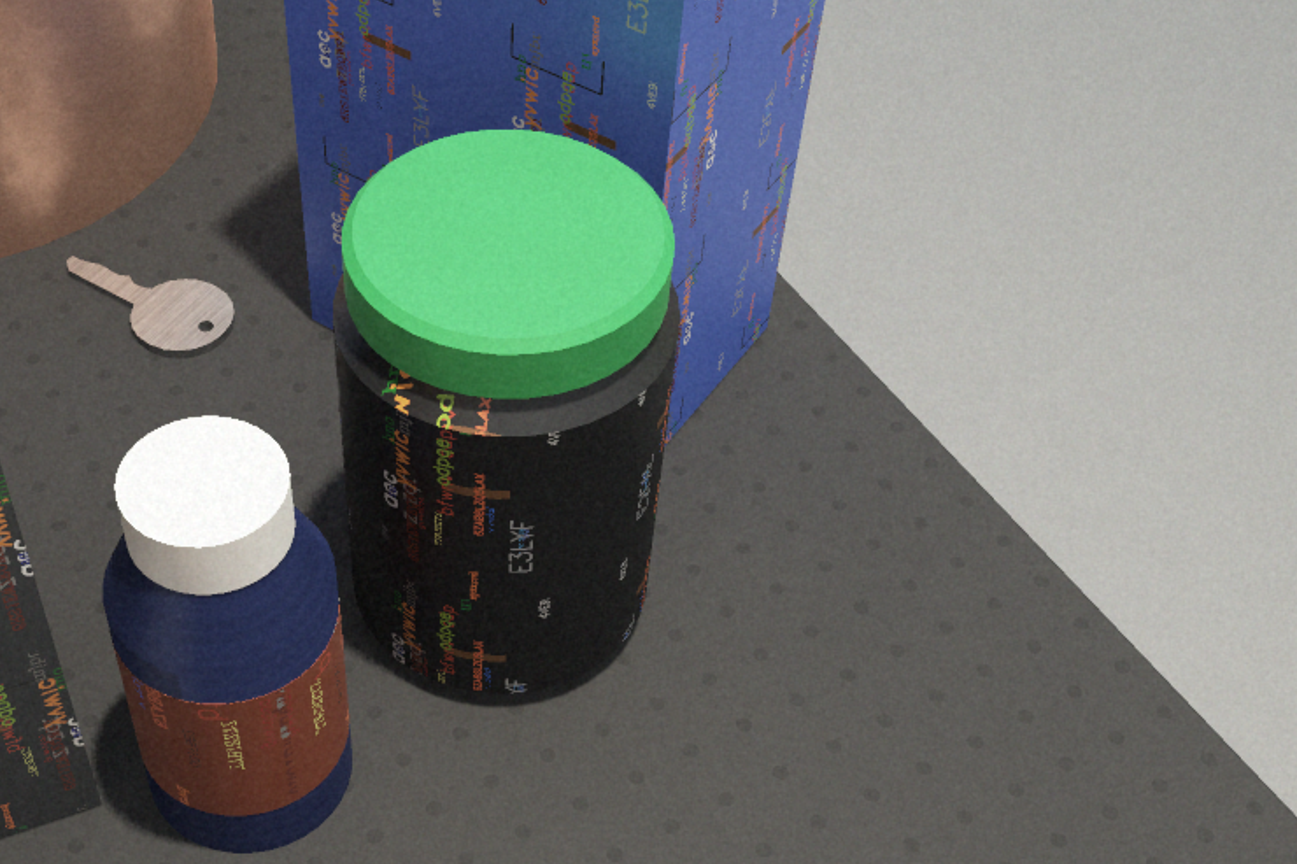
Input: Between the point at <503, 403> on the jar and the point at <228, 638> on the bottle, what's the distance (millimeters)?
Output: 64
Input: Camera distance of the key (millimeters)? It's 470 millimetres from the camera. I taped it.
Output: 470
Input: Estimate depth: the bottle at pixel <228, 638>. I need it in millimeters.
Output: 322
